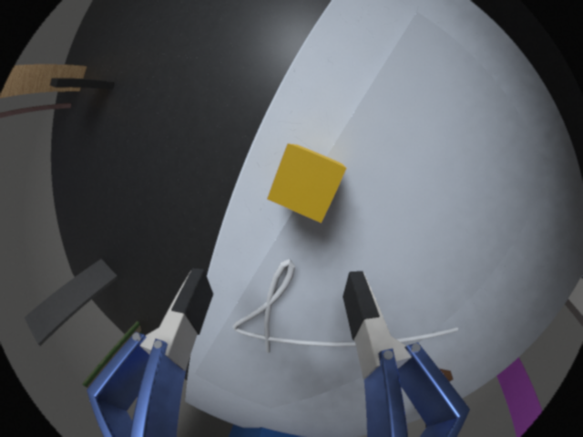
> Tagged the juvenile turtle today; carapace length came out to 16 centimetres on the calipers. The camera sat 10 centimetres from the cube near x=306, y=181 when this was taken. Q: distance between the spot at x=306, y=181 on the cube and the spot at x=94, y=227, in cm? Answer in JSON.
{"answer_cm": 271}
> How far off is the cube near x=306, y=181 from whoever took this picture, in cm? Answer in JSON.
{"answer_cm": 10}
